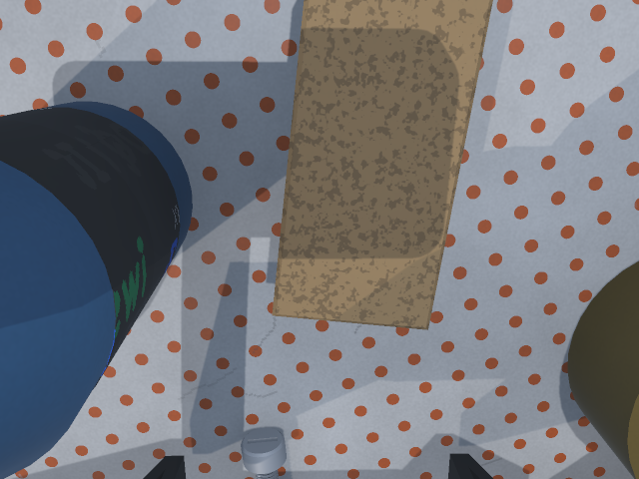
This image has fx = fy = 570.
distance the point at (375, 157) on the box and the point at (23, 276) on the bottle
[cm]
approx. 5.8 centimeters

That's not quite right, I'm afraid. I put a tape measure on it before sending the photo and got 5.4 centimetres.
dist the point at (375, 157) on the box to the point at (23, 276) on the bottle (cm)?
5.4 centimeters

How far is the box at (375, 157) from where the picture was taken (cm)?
approx. 9 centimeters

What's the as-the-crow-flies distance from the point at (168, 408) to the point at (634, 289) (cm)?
approx. 11.2 centimeters

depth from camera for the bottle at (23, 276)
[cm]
approx. 5.6 centimeters

